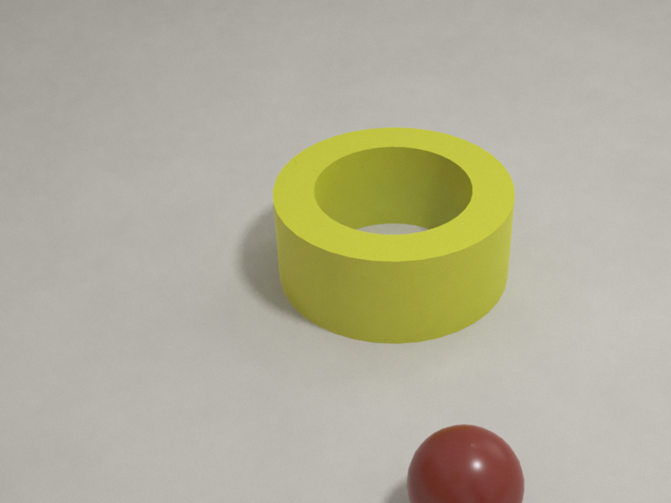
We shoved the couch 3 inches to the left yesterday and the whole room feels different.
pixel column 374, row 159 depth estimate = 20 inches.
